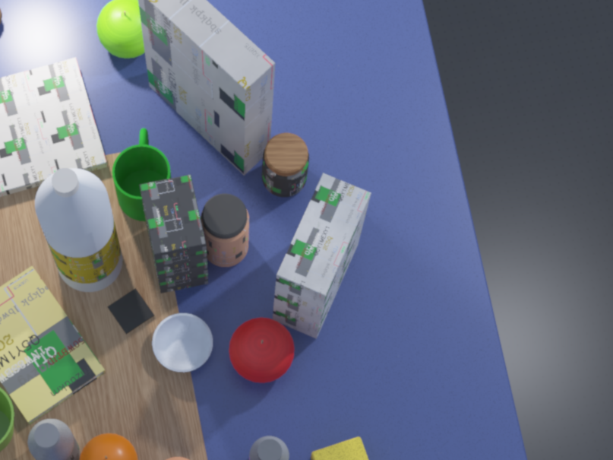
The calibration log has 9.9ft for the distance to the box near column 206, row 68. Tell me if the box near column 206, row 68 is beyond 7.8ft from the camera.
yep
